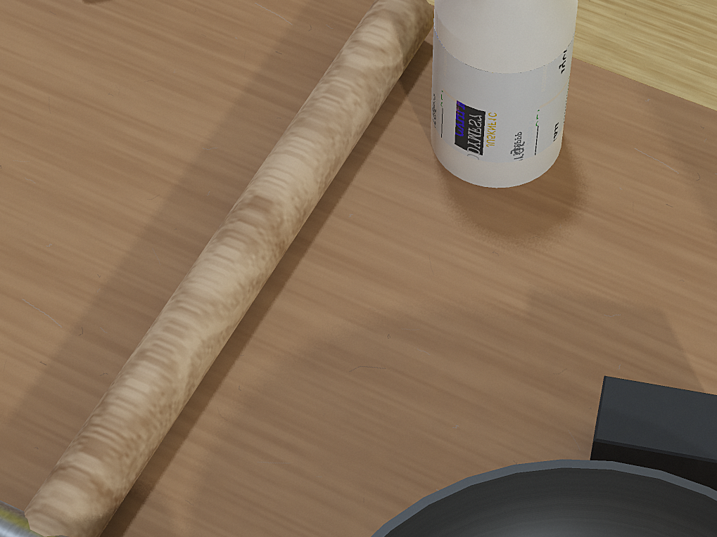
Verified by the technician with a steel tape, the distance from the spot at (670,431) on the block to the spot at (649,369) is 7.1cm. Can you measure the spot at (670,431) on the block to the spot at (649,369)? 7.1cm.
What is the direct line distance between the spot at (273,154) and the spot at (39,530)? 22.9cm.
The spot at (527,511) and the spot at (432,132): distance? 24.2cm.
